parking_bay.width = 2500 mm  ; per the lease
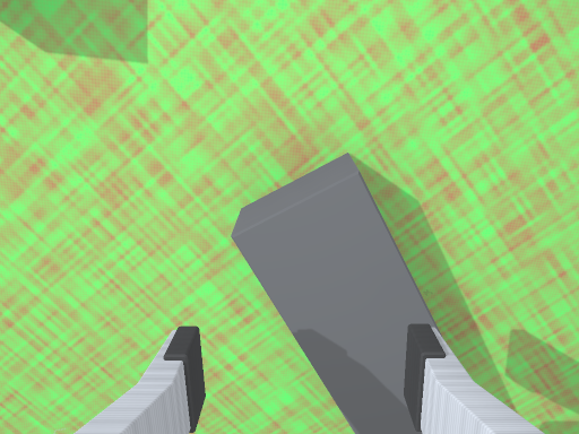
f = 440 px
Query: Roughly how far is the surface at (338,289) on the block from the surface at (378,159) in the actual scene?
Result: Roughly 59 mm in a straight line.
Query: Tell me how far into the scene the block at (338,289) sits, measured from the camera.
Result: It's roughly 168 mm from the lens.
